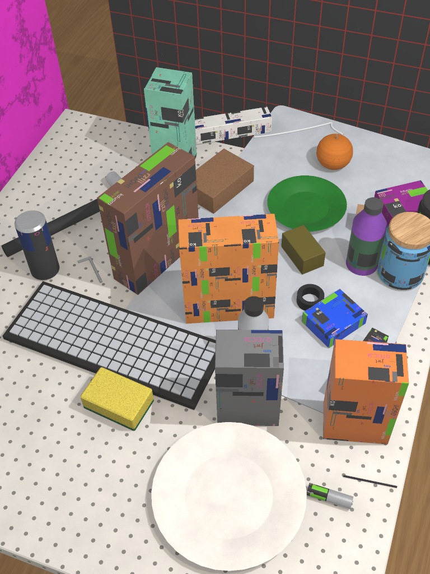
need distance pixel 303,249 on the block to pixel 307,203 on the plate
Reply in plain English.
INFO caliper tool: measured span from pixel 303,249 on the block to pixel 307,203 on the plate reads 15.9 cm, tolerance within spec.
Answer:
It comes to 15.9 cm.
